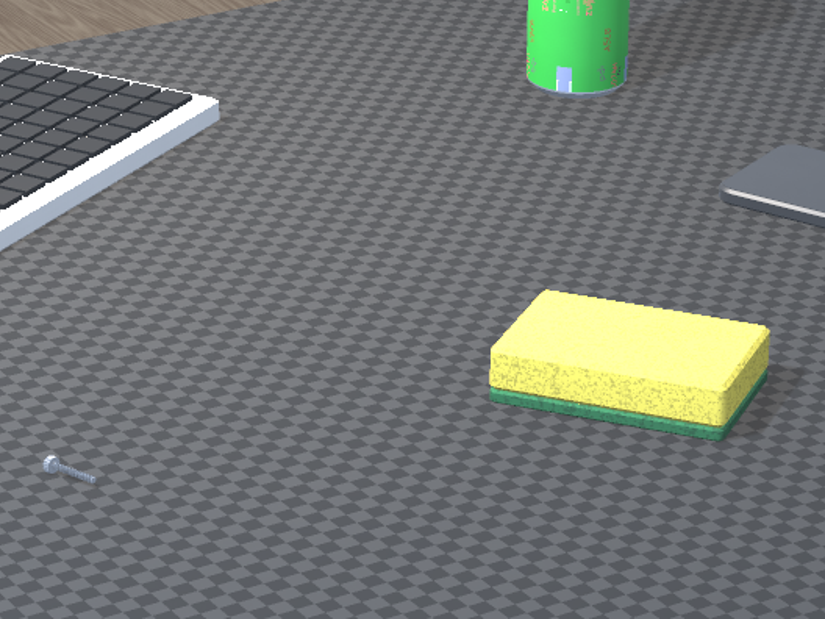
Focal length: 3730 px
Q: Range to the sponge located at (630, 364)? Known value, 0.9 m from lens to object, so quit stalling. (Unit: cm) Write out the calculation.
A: Distance = 90.0 cm (from the question)
There's nothing to calculate: the depth is 90.0 cm.
